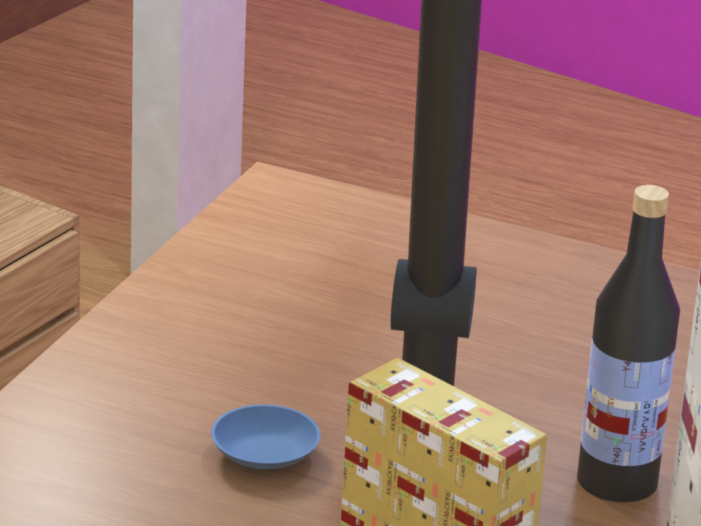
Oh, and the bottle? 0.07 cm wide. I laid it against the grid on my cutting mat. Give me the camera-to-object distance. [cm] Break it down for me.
0.07 cm can't be right, so I'll go by the picture.
Real span ≈ 7.5 cm
Edges: (592, 338), (675, 348)
Apparent span = √((675 − 592)² + (348 − 338)²) = 84 px
Focal length ≈ 2520 px
Depth = focal length × real span ÷ apparent span = 2520 × 7.5 ÷ 84 = 225.0 cm
